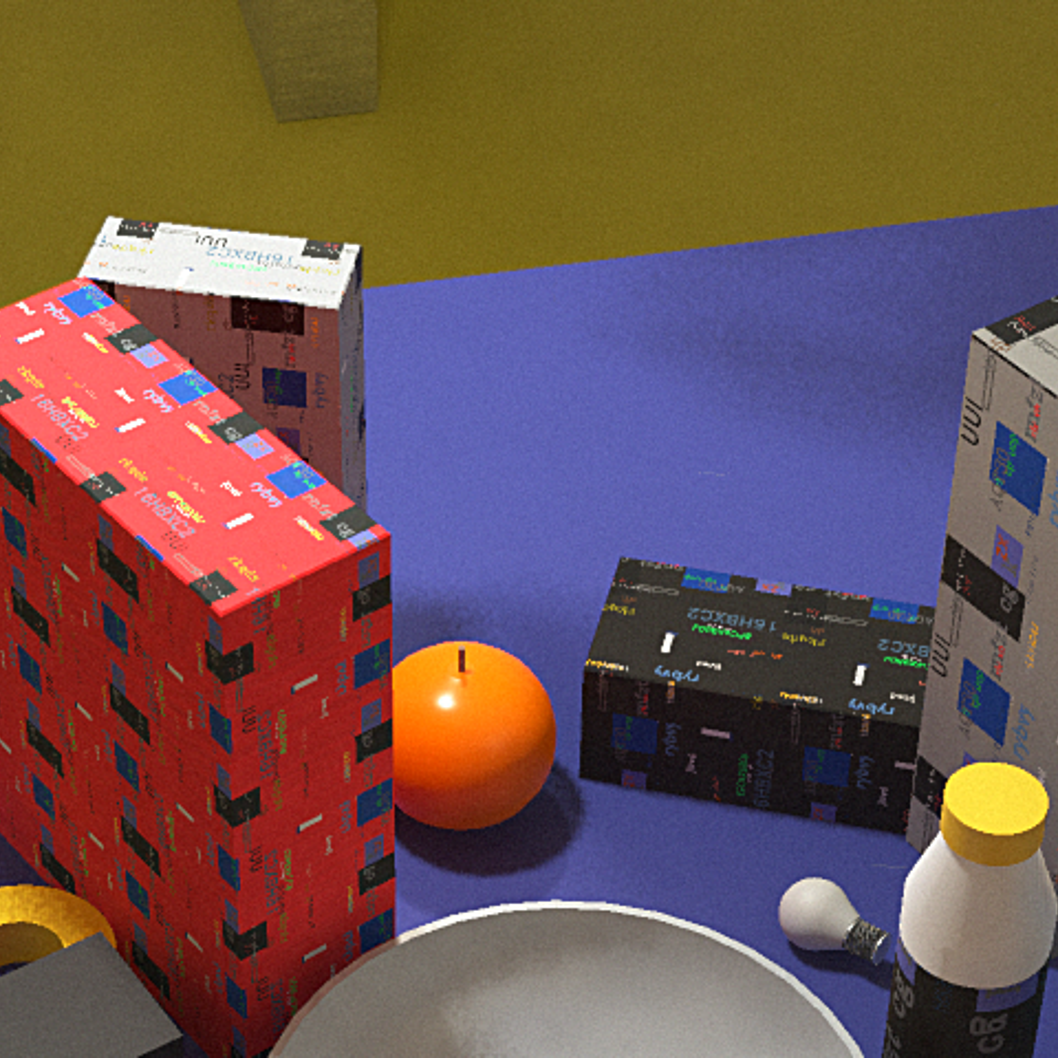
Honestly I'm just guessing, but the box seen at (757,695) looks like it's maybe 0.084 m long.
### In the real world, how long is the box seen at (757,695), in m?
0.115 m

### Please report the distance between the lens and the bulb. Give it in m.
1.053 m

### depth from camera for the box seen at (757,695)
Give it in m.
1.088 m

